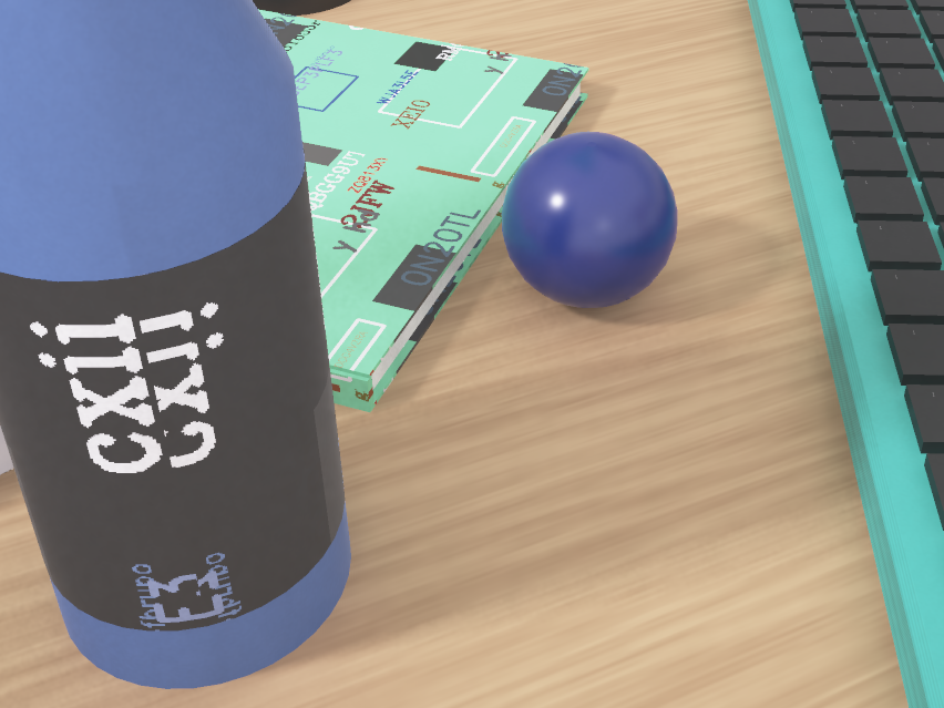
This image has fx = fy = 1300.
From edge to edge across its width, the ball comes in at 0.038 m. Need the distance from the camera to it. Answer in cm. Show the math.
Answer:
True size = 3.8 cm (given)
Edges: (502, 219), (677, 219)
Size in pixels = 677 − 502 = 175 px
Depth = focal length × true size ÷ size in pixels = 1300 × 3.8 ÷ 175 = 28.2 cm
